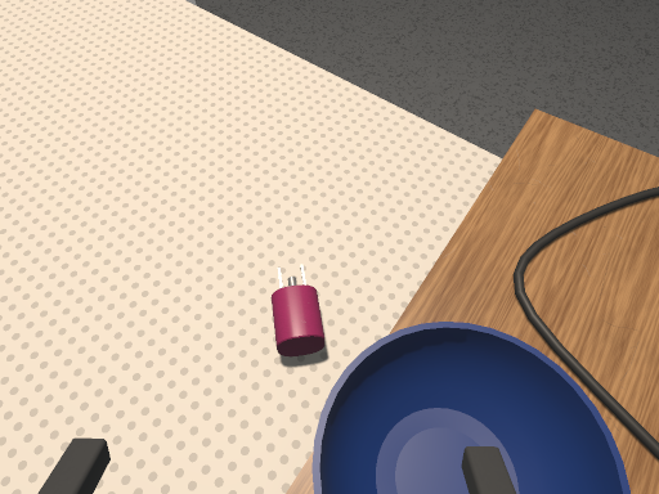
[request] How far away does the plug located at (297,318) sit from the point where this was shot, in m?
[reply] 0.243
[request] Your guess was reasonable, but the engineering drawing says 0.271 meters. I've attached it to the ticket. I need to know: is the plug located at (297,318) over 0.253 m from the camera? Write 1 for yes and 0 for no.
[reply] 1
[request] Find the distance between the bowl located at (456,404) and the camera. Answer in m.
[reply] 0.263
